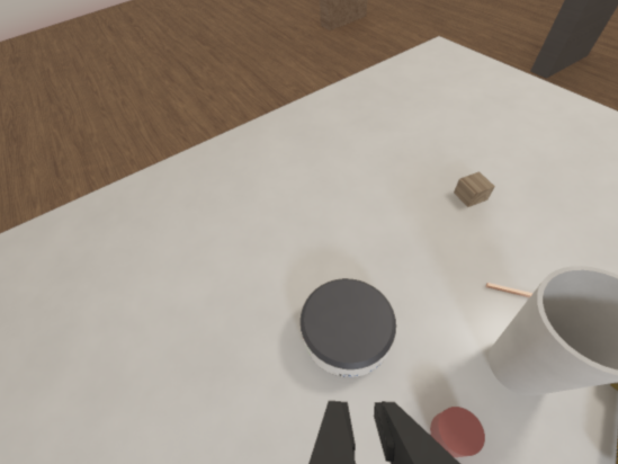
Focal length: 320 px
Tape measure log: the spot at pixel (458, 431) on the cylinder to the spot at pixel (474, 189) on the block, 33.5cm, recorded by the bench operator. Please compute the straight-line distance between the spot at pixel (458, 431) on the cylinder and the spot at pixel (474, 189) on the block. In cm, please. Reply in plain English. Straight line: 33.5cm.
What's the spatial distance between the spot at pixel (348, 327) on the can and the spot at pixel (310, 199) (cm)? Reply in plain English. I get 25.1cm.
